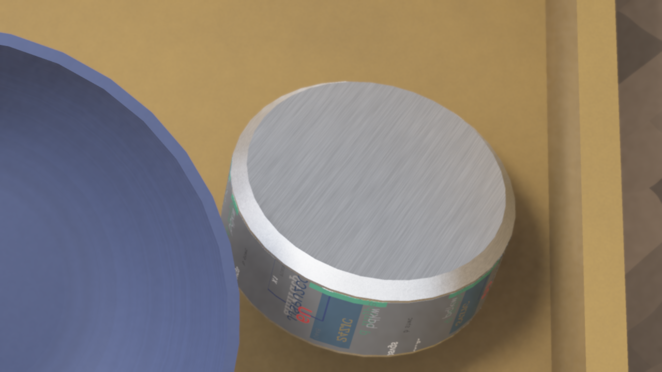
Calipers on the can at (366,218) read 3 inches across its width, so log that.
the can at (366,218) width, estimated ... 3 inches
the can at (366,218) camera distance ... 17 inches
